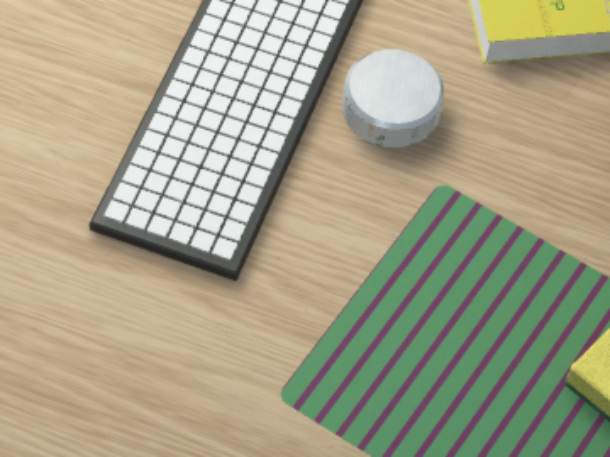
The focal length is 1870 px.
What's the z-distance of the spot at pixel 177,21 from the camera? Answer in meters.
1.67 m
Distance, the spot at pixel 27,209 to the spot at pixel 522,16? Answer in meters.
0.46 m
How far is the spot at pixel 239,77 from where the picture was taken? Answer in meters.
1.62 m
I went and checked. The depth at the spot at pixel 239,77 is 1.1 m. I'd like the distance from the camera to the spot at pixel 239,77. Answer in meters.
1.1 m
